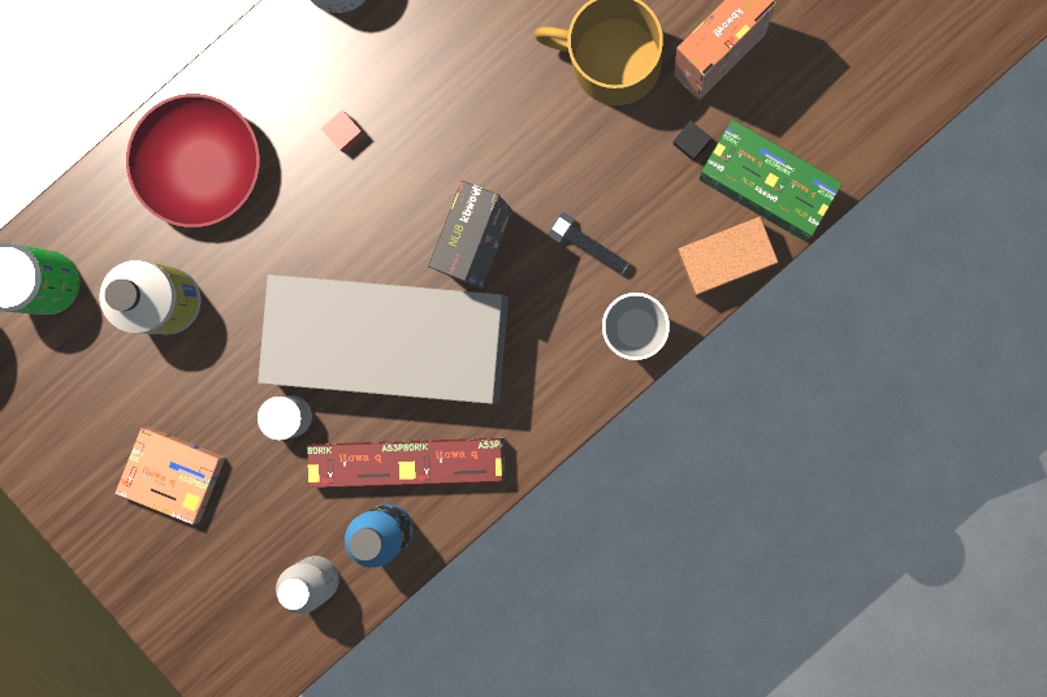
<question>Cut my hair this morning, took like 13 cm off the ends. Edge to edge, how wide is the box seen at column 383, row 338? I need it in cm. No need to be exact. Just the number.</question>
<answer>11</answer>
